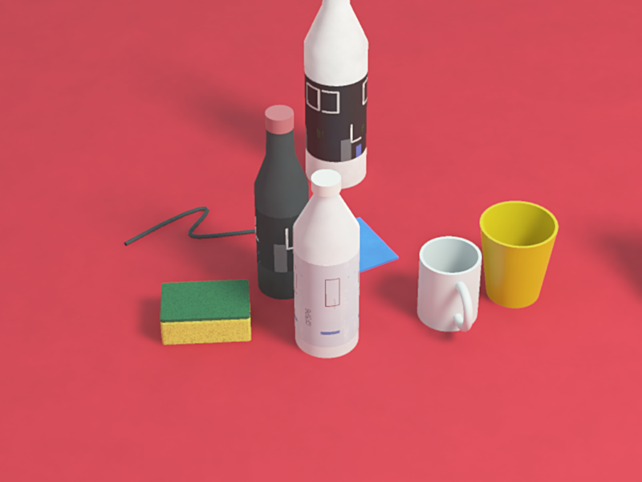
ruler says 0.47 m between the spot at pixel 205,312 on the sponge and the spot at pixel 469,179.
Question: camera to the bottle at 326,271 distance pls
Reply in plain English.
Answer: The depth is 1.65 m.

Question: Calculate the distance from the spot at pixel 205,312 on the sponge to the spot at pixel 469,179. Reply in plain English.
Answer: Based on your figure, 0.47 m.

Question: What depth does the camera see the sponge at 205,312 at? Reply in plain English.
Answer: The depth is 1.73 m.

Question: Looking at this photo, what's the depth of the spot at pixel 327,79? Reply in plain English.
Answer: The camera is 1.9 m from the spot at pixel 327,79.

